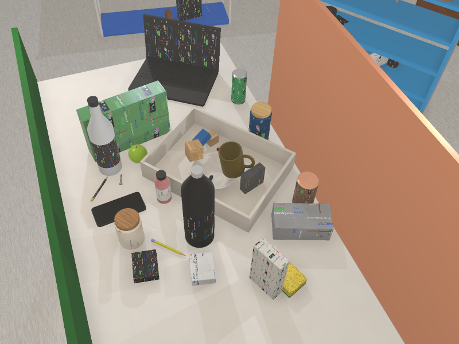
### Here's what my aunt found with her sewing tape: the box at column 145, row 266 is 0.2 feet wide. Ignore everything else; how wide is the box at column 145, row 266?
0.2 feet

